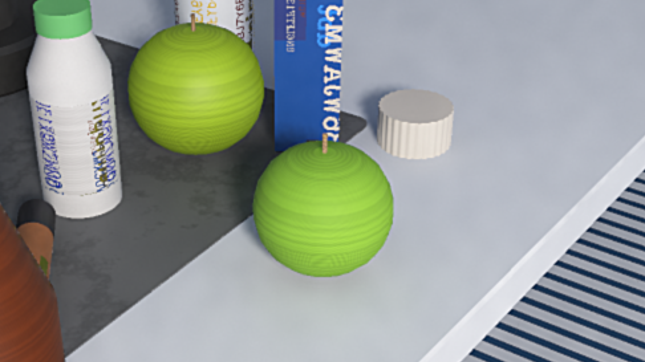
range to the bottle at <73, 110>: 64.4 cm
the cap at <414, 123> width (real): 4.5 cm
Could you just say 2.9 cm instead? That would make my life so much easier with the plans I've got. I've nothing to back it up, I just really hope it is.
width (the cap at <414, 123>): 4.5 cm
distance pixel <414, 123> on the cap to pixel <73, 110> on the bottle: 20.9 cm
